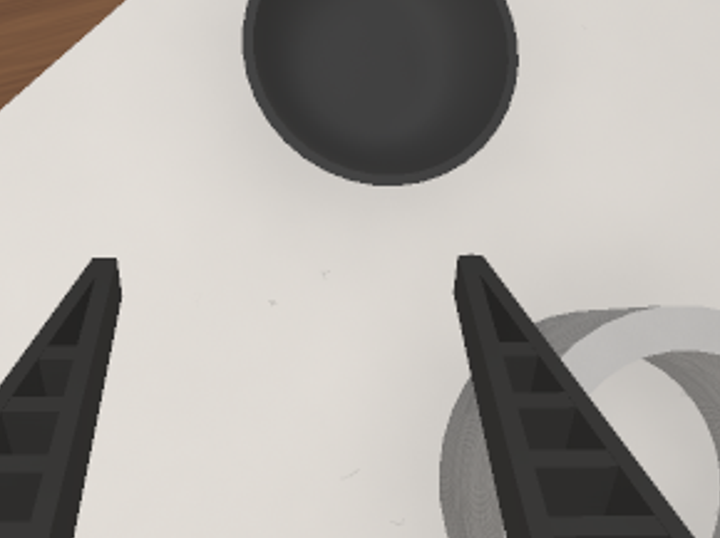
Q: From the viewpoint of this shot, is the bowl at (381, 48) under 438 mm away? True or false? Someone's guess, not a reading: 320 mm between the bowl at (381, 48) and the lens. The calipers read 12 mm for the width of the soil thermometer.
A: true
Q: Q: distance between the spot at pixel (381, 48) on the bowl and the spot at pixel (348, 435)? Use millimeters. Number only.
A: 113
